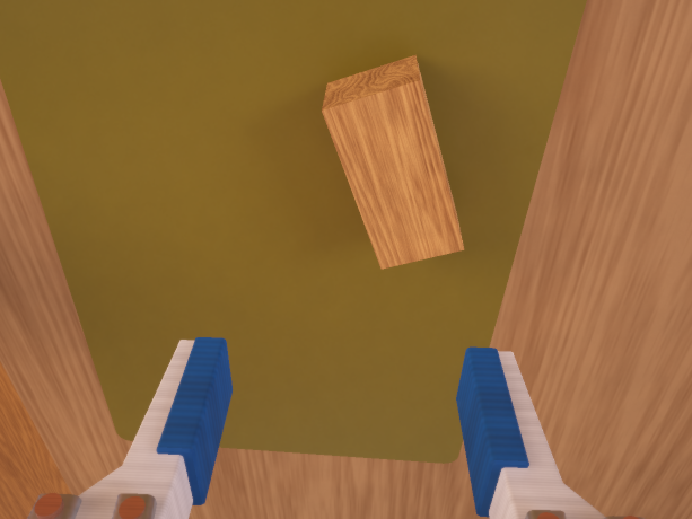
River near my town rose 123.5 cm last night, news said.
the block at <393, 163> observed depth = 24 cm.
